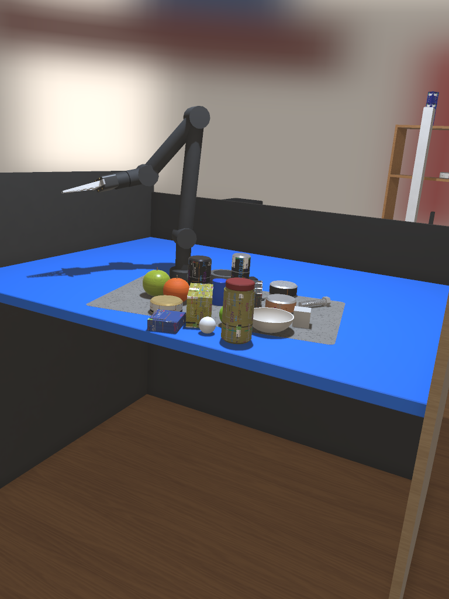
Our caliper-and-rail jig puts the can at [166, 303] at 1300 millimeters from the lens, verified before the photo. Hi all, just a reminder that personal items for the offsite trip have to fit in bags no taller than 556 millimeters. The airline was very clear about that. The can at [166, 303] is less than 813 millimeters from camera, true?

No

